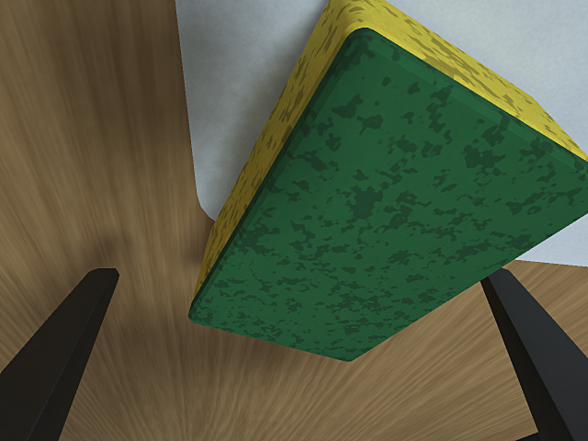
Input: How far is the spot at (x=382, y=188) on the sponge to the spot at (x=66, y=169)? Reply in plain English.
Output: ~10 cm
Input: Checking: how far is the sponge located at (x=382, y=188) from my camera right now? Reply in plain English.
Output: 6.4 cm, roughly.
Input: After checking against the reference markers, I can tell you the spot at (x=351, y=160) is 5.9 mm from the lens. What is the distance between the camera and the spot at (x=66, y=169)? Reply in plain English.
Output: 11.1 cm, roughly.
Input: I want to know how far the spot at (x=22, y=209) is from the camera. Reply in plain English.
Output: The spot at (x=22, y=209) sits about 12.5 cm away.
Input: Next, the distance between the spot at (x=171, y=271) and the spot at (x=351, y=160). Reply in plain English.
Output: About 11.3 cm apart.
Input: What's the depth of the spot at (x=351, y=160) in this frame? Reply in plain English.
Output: About 5.9 cm, going by the photo. Is 5.9 mm a typo?
